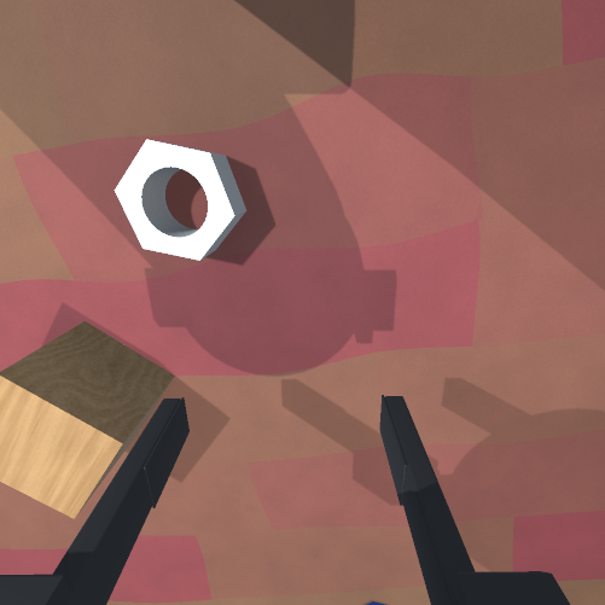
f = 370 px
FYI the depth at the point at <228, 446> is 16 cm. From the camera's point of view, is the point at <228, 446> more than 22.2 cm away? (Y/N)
N
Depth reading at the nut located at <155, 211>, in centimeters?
11.8
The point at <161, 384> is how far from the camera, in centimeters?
14.1
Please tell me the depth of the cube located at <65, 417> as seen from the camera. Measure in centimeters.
11
